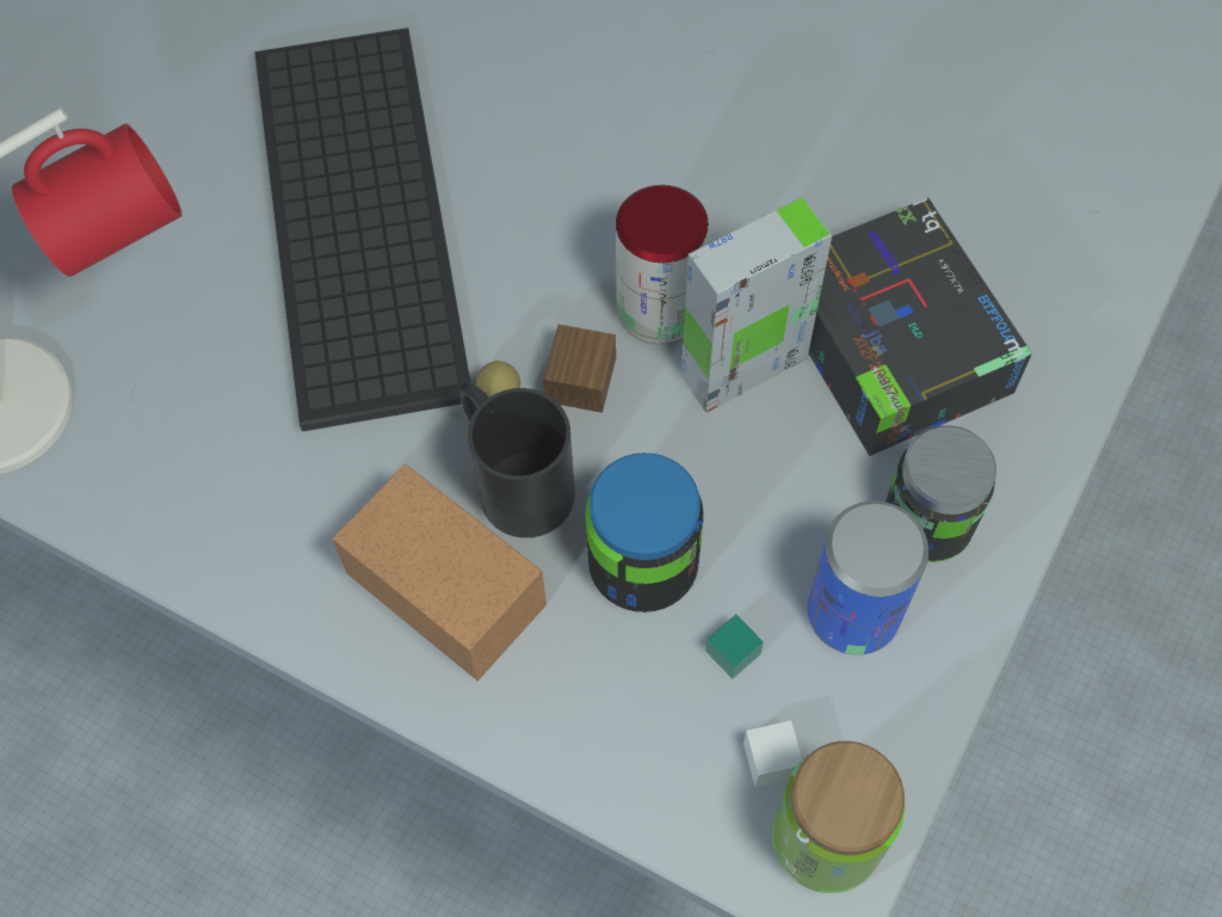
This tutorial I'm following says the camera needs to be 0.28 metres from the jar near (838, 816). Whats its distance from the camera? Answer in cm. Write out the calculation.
Real span ~ 6.8 cm
Opposite edges: (786, 790), (891, 843)
Span in pixels = sqrt((891 - 786)**2 + (843 - 790)**2) = 118 px
Focal length ~ 1610 px
Depth = focal length * real span / span in pixels = 1610 * 6.8 / 118 = 92.8 cm
